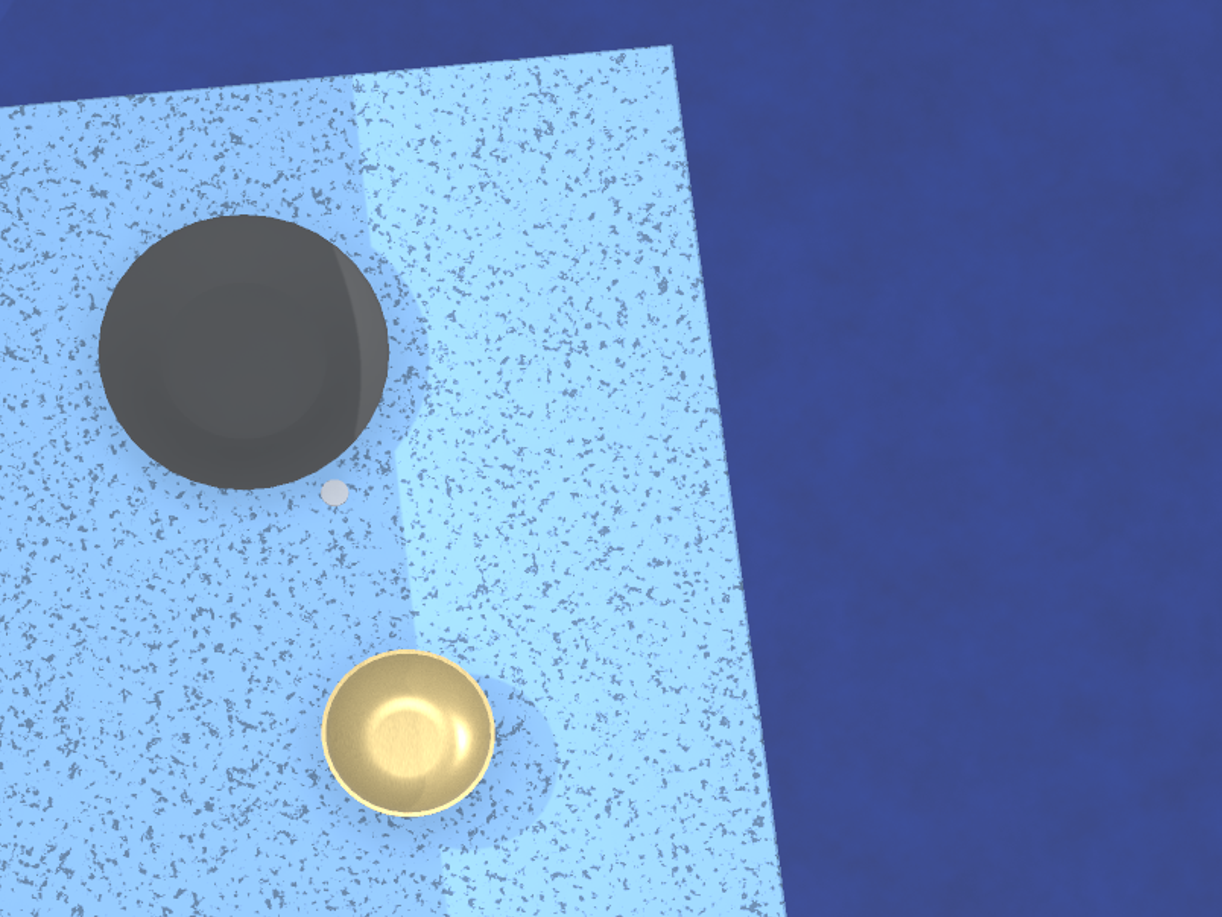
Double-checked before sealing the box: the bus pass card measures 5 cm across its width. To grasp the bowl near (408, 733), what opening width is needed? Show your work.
Depth ~ 414.5 cm
Edges: (322, 732), (494, 732)
Span in the image = 494 - 322 = 172 px
Focal length ~ 5950 px
Physical span = depth * span in the image / focal length = 414.5 * 172 / 5950 = 12.0 cm
